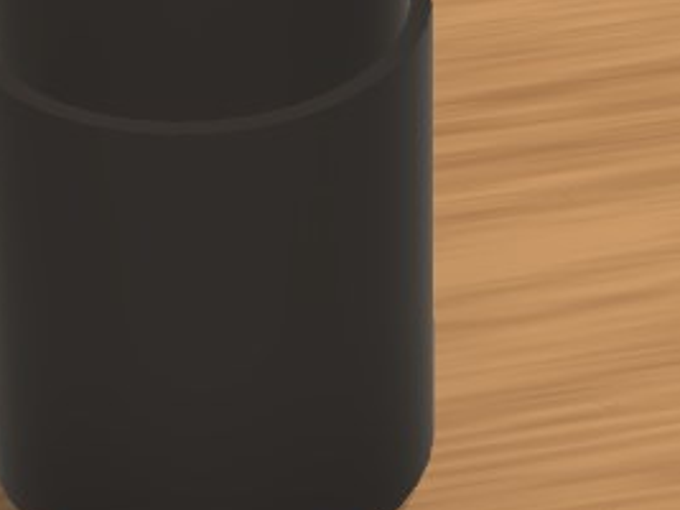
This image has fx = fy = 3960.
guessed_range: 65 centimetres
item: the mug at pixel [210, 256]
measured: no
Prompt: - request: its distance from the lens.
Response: roughly 53.8 centimetres

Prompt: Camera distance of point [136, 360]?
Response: roughly 54.9 centimetres

